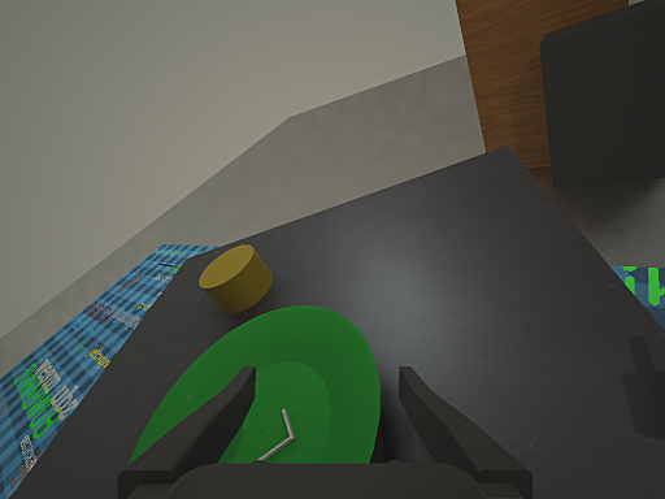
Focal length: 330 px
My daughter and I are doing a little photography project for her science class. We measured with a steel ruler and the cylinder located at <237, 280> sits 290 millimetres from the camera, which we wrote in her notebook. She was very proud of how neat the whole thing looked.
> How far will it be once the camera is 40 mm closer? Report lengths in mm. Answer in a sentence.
That would be 250 mm.
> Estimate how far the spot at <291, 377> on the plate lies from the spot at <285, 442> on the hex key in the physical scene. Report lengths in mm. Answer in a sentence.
It comes to 42 mm.
